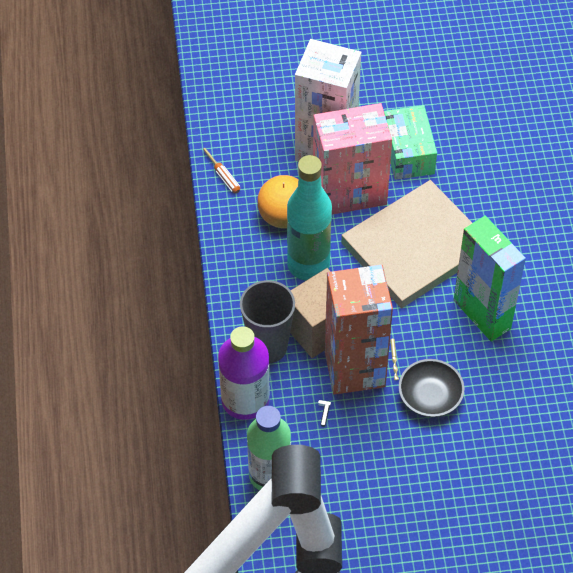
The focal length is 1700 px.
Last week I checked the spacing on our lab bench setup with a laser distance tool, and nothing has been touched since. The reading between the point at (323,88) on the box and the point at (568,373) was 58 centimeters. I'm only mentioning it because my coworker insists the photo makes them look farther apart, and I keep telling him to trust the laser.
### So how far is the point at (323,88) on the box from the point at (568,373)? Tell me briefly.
58 centimeters, going by the figure you gave.

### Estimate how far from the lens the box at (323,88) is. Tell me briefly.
Depth: 264 centimeters.

